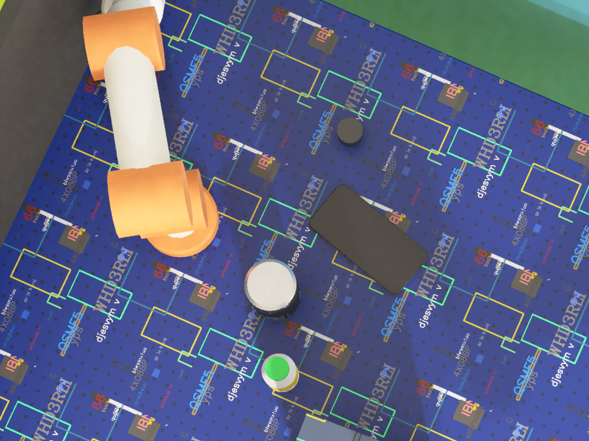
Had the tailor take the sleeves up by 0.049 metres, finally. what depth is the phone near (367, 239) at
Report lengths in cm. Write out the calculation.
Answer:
True span ≈ 15.4 cm
Endpoints: (323, 202), (412, 276)
Apparent span = √((412 − 323)² + (276 − 202)²) = 116 px
Focal length ≈ 1890 px
Distance = focal length × true span ÷ apparent span = 1890 × 15.4 ÷ 116 = 250.9 cm
